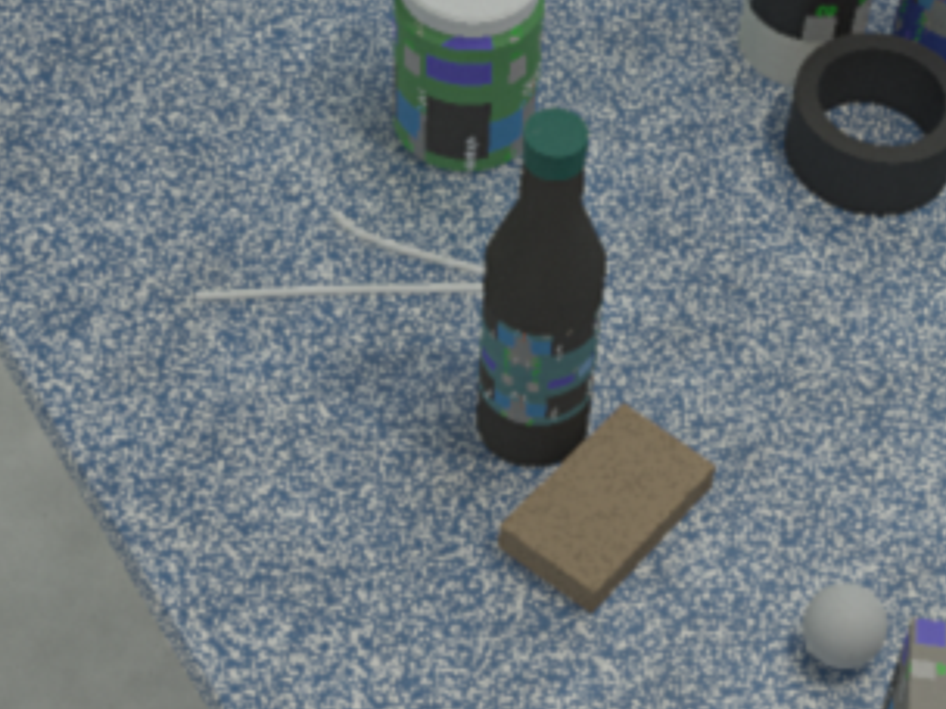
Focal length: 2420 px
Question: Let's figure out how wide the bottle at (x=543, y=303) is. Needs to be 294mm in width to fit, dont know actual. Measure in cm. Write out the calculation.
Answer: Depth ≈ 117.0 cm
Opposite edges: (482, 285), (600, 292)
Span in pixels = √((600 - 482)² + (292 - 285)²) = 118 px
Physical span = depth · span in pixels / focal length = 117.0 · 118 / 2420 = 5.7 cm
